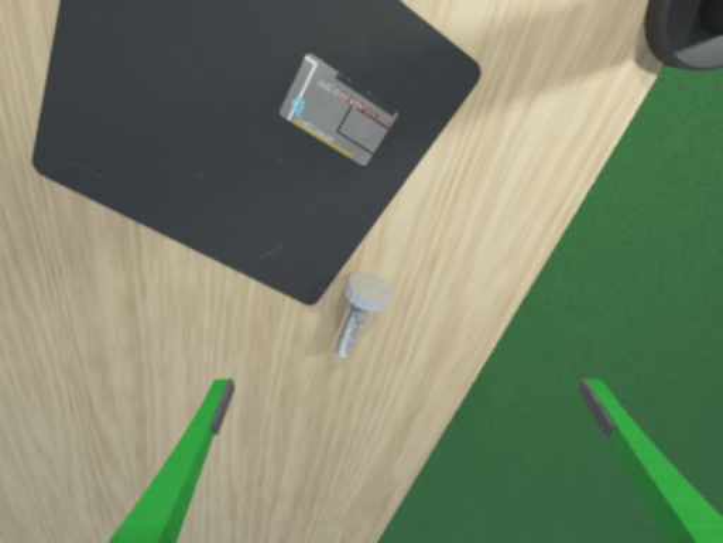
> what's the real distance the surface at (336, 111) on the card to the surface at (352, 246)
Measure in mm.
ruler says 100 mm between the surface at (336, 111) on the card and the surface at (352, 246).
100 mm
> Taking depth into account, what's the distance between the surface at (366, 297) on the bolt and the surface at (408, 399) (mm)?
about 166 mm
